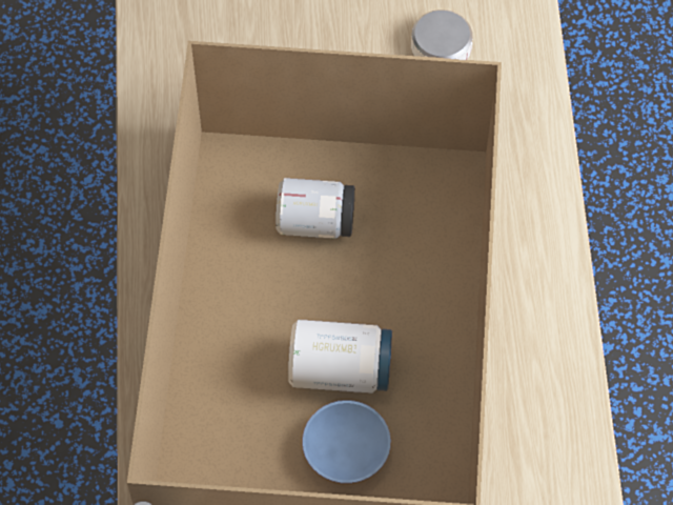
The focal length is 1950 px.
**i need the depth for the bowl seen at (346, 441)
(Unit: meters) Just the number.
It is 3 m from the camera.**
3

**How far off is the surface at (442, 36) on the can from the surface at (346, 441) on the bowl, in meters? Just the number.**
0.74

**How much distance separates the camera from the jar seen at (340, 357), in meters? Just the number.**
2.96

